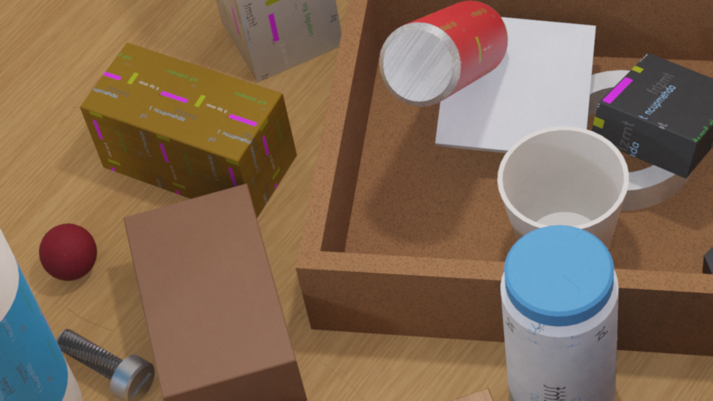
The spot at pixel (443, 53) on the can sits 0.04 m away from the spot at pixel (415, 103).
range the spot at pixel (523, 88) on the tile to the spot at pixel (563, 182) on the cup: 0.085 m
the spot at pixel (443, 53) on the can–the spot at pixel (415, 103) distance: 0.04 m
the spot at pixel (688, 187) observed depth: 1.232 m
